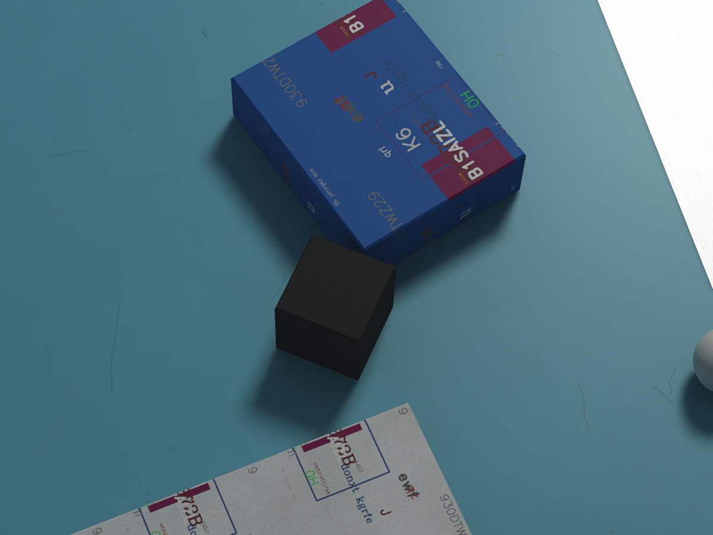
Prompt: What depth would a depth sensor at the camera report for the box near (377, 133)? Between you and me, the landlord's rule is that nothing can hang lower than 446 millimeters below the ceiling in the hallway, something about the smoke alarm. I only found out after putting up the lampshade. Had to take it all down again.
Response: approx. 776 millimeters

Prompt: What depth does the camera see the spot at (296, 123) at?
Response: approx. 777 millimeters

